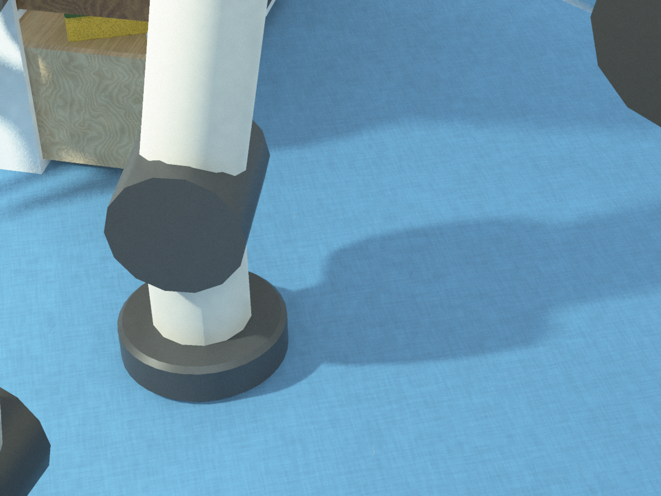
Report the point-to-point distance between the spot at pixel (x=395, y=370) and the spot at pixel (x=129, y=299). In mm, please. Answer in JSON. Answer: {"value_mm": 212}
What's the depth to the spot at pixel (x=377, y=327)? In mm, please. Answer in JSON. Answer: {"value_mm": 1100}
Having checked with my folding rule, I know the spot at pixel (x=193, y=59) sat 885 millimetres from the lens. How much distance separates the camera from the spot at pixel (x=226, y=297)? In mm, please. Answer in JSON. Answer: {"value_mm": 1016}
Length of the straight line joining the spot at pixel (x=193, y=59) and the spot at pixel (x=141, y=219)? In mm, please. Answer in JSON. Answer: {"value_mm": 125}
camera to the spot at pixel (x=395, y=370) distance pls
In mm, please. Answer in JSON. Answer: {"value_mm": 1059}
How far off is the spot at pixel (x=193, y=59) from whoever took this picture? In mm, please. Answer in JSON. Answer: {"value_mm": 885}
